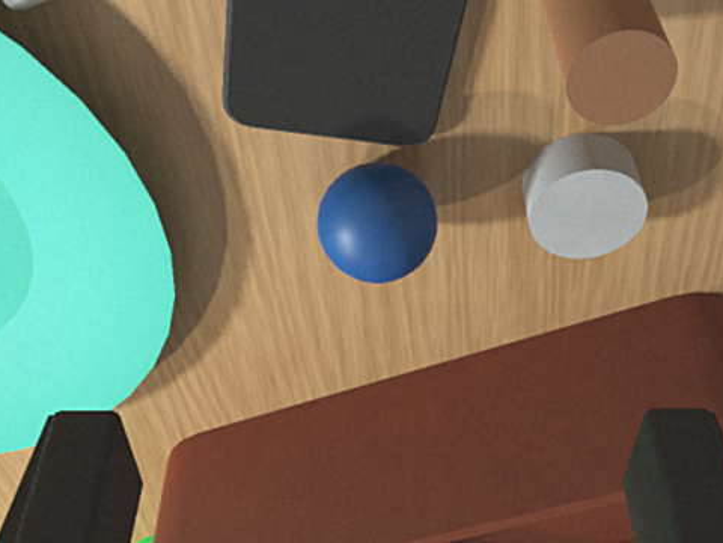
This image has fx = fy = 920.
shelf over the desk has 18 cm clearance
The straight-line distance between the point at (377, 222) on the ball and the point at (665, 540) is 19.3 cm.
